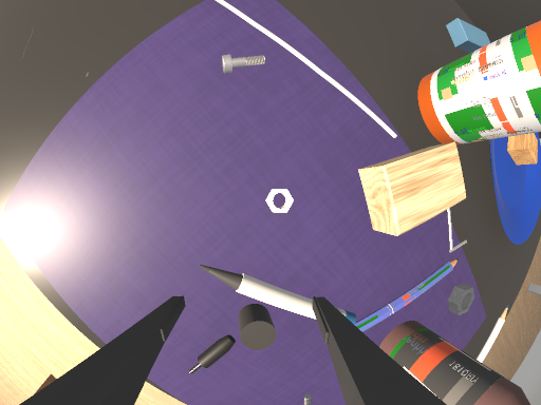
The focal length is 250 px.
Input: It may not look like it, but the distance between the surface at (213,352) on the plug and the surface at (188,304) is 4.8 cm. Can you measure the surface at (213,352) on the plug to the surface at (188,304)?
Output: 4.8 cm.
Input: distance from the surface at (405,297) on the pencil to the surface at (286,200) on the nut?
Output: 16.1 cm.
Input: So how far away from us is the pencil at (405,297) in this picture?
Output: 21.1 cm.
